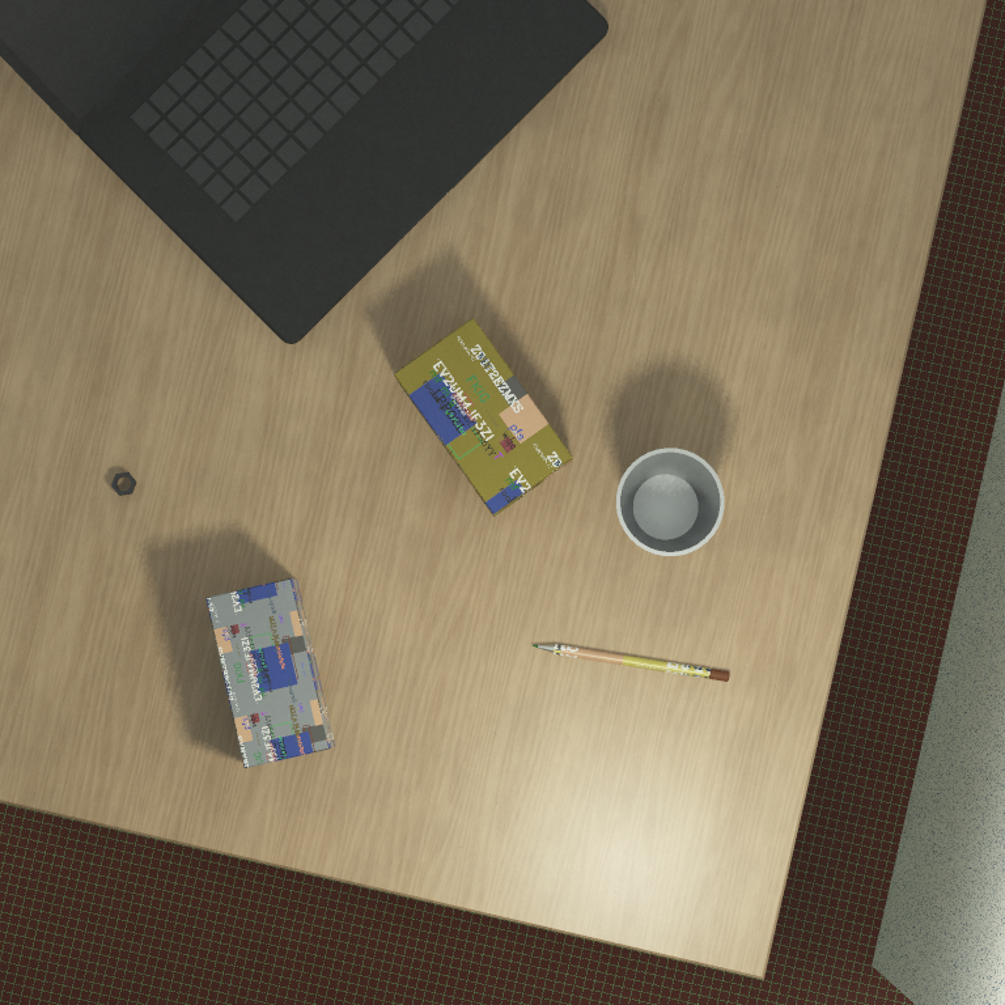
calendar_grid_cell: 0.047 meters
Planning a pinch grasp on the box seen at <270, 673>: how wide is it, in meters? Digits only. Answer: 0.07
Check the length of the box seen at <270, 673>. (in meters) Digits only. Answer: 0.12
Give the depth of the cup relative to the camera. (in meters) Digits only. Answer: 2.83
